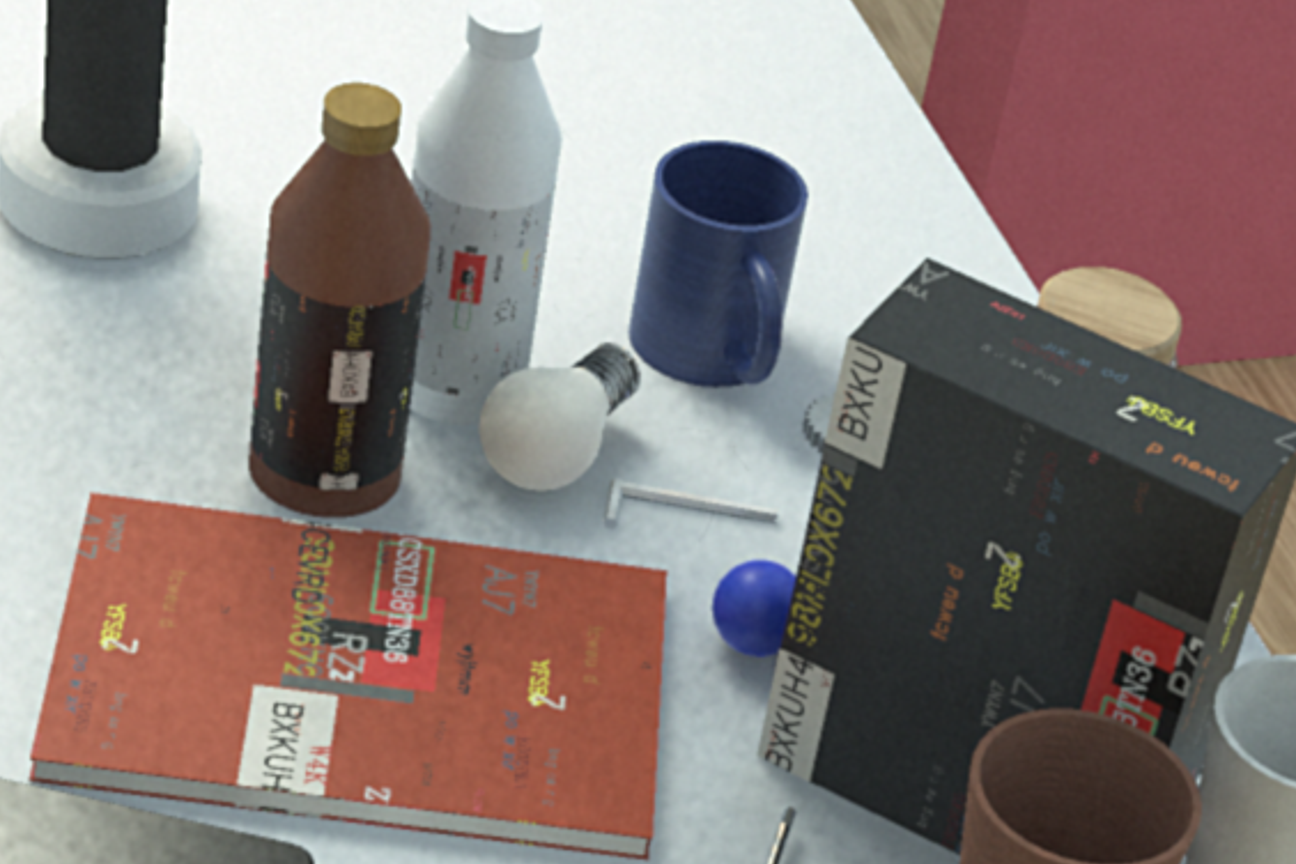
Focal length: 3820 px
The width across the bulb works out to 4 centimeters.
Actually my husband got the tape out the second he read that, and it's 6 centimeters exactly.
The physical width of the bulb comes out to 6 centimeters.
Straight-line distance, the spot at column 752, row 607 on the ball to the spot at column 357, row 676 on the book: 21 centimeters.
